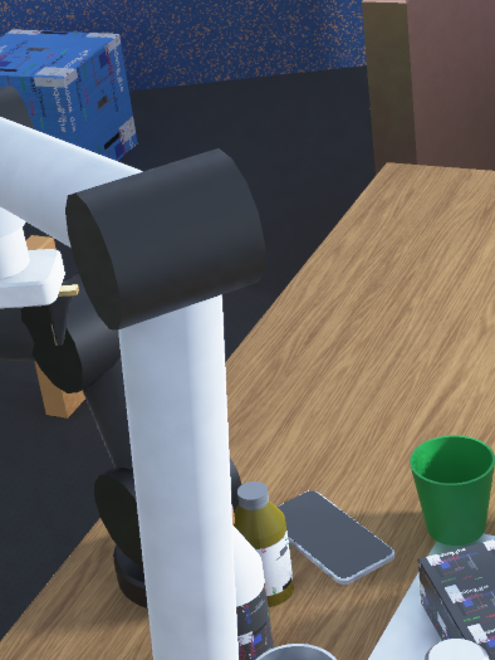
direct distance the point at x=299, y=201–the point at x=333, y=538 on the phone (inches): 98.3
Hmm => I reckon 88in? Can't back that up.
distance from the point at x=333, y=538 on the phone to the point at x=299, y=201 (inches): 98.3
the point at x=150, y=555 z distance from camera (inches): 40.2
